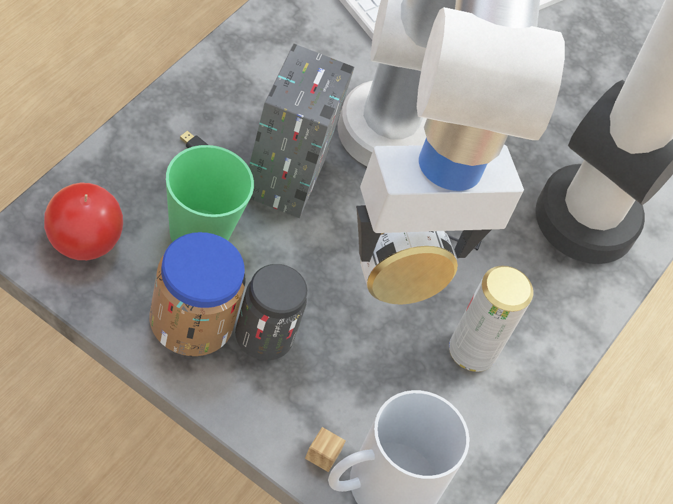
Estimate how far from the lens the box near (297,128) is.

4.8 ft

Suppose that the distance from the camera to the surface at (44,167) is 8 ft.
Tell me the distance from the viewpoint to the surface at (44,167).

8 ft

